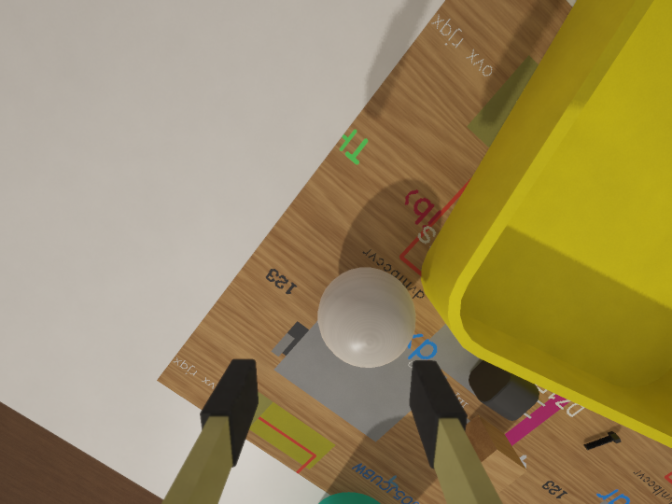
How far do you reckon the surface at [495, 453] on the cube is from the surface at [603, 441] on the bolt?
3.8 in or so.
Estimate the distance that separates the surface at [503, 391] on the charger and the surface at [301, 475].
Straight line: 7.1 in.
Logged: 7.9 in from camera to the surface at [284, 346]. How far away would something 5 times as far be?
Going by the figure you gave, it's 39.5 in.
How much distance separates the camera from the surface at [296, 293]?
7.5 in from the camera.
